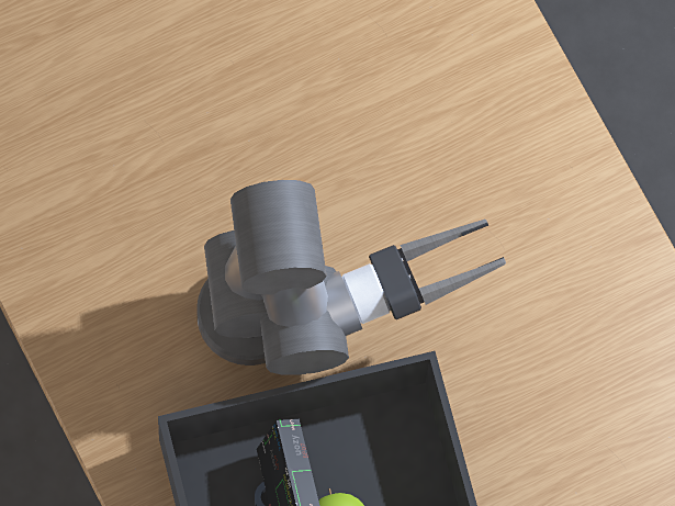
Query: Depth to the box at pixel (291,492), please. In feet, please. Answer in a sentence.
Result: I'd estimate 16.3 ft.
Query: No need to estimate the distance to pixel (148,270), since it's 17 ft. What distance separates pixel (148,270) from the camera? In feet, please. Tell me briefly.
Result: 17 ft.
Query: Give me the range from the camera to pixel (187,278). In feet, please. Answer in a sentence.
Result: The camera is 17 ft from pixel (187,278).
